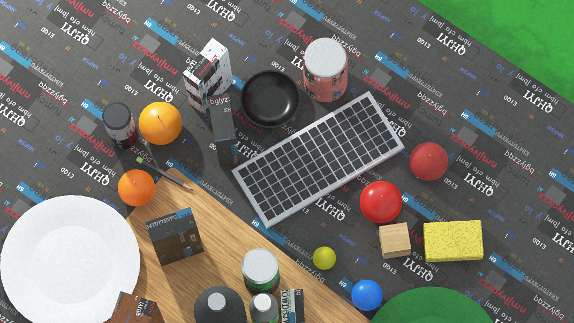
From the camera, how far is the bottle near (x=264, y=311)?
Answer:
3.51 metres
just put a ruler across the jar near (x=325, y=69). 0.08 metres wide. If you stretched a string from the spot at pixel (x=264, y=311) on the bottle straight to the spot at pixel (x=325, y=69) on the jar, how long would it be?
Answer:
0.45 metres
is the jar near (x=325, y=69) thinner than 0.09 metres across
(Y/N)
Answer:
Y
